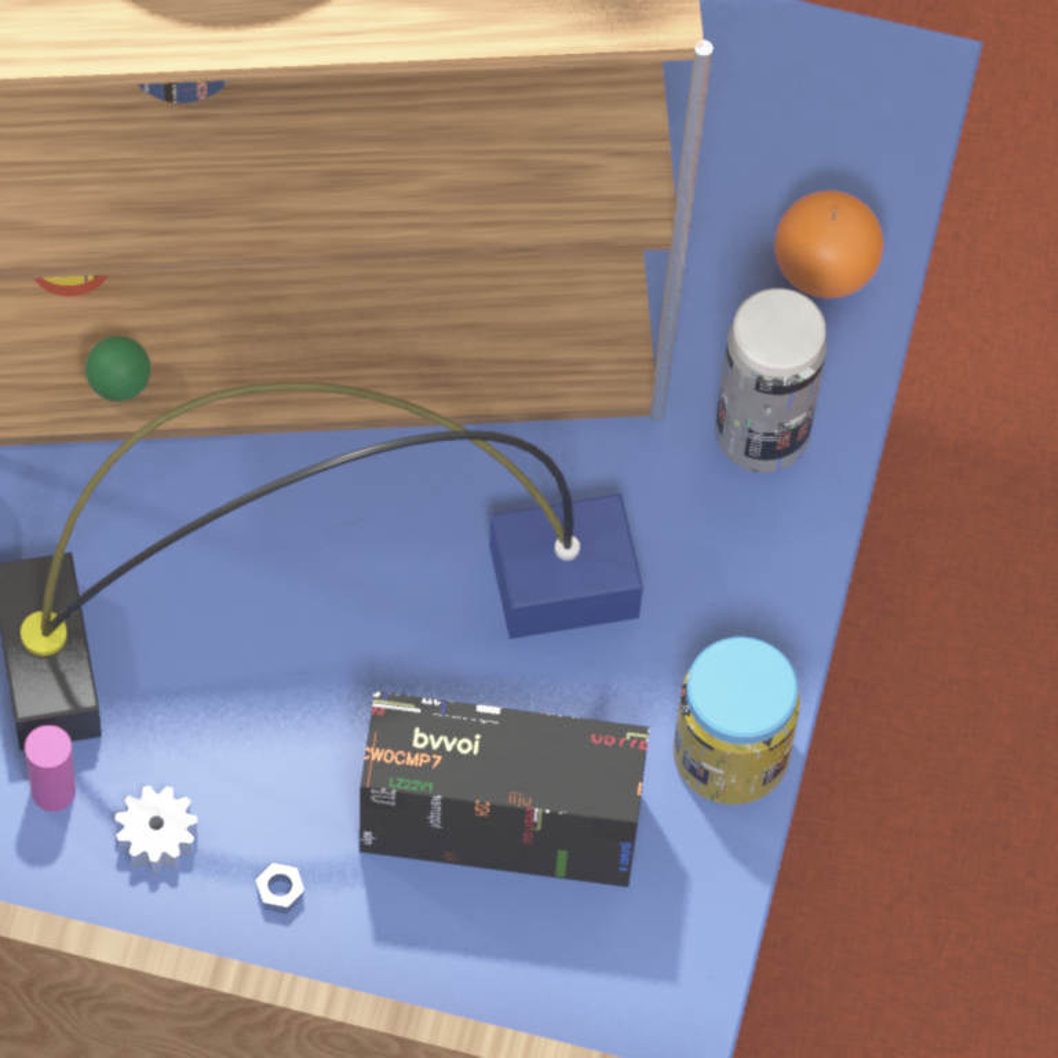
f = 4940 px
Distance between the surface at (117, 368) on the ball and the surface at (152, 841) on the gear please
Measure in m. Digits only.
0.32

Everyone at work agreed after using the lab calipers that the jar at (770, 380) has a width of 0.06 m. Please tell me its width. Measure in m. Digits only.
0.06

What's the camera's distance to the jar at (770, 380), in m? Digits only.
3.02

